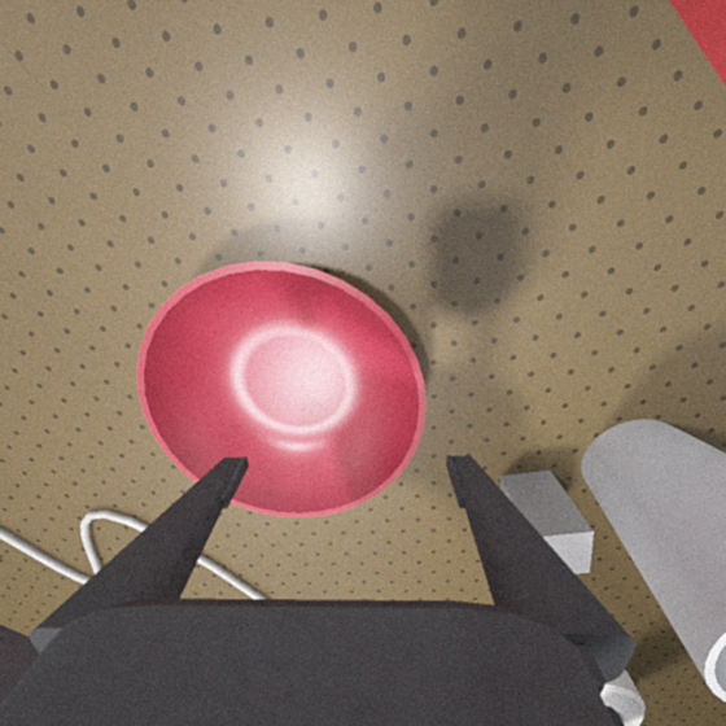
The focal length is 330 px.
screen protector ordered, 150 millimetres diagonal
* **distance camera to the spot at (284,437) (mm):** 191
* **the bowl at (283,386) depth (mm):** 179
